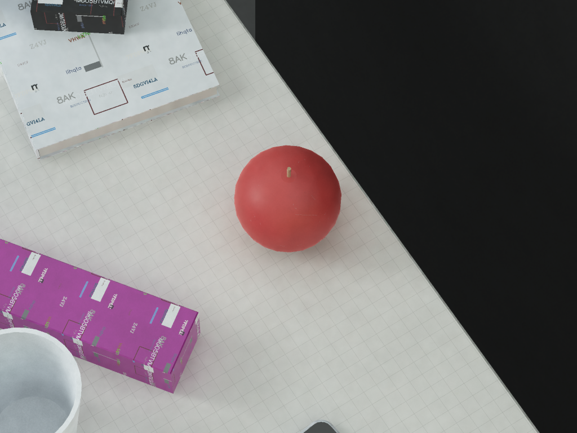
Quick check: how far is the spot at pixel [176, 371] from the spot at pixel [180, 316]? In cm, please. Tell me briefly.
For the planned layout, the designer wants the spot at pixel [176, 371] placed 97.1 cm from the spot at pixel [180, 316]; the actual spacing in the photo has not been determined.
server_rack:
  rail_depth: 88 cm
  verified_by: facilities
That's roughly 3.6 cm.
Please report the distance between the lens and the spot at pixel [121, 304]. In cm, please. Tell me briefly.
Estimated at 103.3 cm.
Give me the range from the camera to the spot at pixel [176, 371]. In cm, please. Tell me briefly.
The spot at pixel [176, 371] sits about 102.8 cm away.
